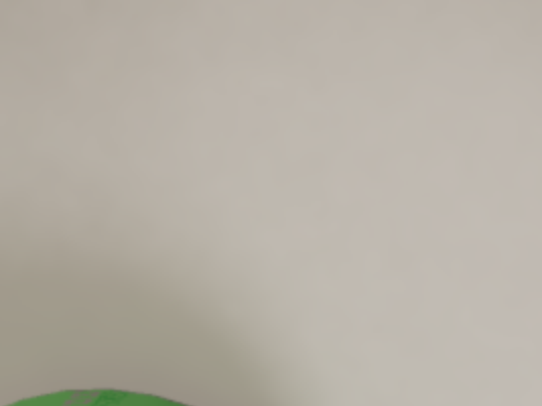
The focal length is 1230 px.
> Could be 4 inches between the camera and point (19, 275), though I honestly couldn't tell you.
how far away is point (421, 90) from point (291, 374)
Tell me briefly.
The straight-line distance between point (291, 374) and point (421, 90) is 2.1 inches.
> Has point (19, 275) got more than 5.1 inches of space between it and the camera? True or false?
True
